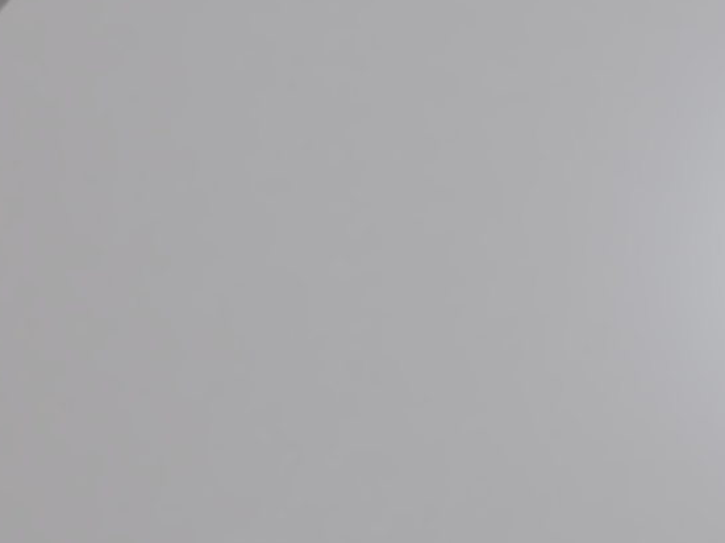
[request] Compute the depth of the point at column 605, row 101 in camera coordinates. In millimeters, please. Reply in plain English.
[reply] 345 mm from the camera.
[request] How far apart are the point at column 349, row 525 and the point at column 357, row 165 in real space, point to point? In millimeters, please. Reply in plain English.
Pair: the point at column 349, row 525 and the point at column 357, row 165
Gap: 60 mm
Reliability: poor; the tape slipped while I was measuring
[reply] My estimate is 65 mm.
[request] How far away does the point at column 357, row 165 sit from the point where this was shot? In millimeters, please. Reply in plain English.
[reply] Looks like 342 mm.
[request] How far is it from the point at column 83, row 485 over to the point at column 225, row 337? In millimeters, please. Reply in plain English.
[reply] About 35 mm.
